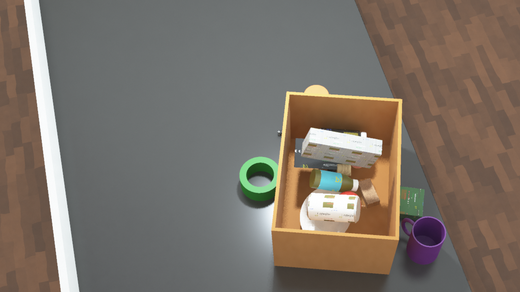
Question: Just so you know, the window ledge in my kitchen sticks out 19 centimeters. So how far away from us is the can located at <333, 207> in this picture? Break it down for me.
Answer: Real size ~ 6.4 cm
Opposite edges: (332, 221), (334, 194)
Size in pixels = sqrt((334 - 332)**2 + (221 - 194)**2) = 27 px
Focal length ~ 730 px
Depth = focal length * real size / size in pixels = 730 * 6.4 / 27 = 173.0 cm
